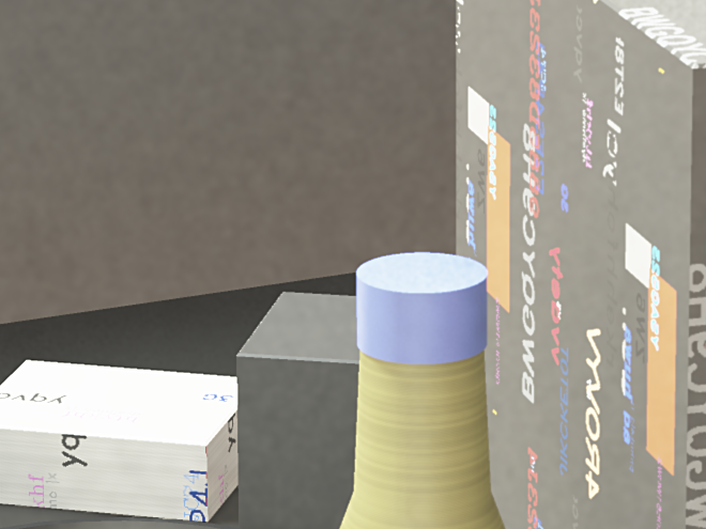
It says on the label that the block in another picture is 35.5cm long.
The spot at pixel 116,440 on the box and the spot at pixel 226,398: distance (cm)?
5.2
